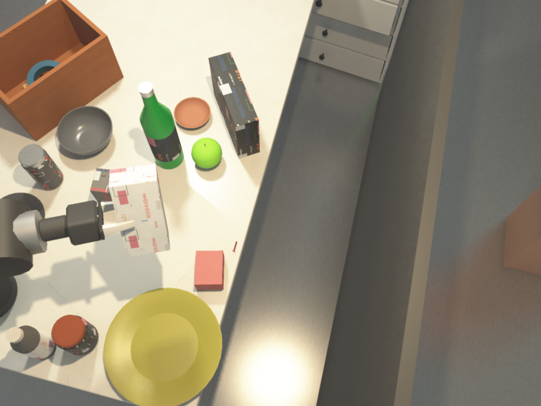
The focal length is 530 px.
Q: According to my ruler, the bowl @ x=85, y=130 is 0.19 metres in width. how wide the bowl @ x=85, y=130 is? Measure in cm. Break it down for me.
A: Real size = 19.0 cm (as stated)
So the width is 19.0 cm.
